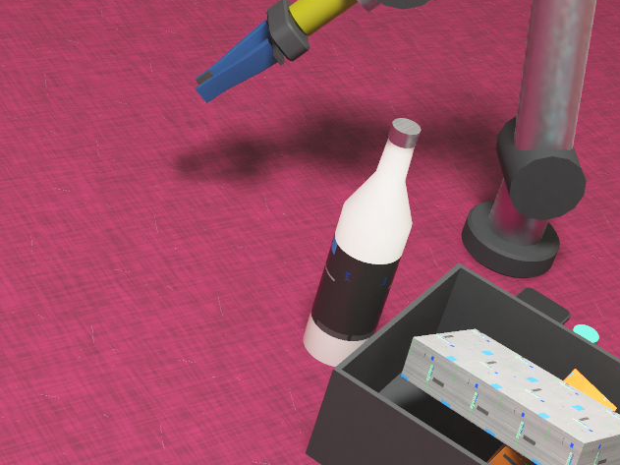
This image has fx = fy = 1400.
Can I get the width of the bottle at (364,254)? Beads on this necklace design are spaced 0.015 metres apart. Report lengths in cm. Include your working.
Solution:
Depth ≈ 148.5 cm
Edge pixels: (336, 231), (402, 253)
Size in the image = √((402 − 336)² + (253 − 231)²) = 70 px
Physical size = depth × size in the image ÷ focal length = 148.5 × 70 ÷ 1400 = 7.4 cm
